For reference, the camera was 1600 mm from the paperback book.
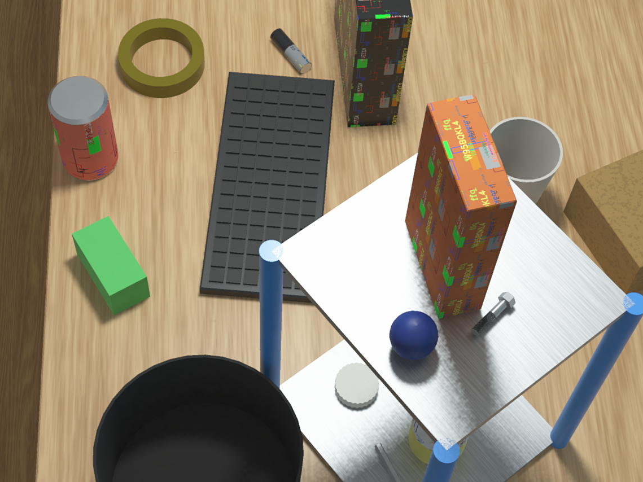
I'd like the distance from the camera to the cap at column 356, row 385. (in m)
1.352
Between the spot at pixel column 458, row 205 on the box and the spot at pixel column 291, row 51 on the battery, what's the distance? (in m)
0.691
